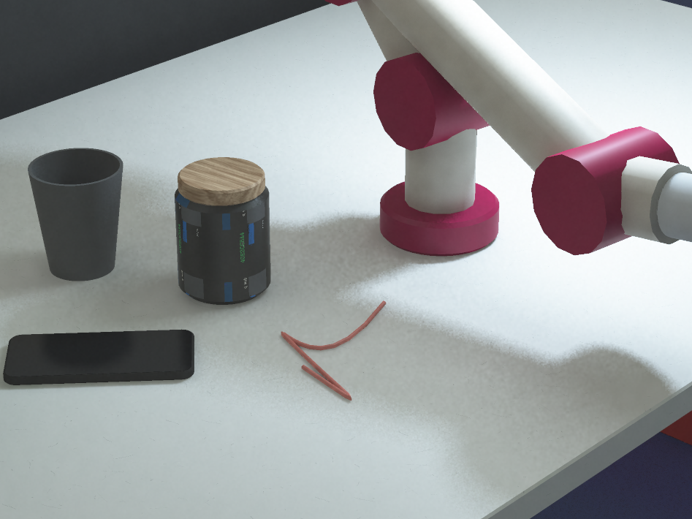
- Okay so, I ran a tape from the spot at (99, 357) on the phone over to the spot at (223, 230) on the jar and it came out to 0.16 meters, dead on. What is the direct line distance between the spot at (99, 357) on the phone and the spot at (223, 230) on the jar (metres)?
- 0.16 meters
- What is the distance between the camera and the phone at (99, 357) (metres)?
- 1.65 meters
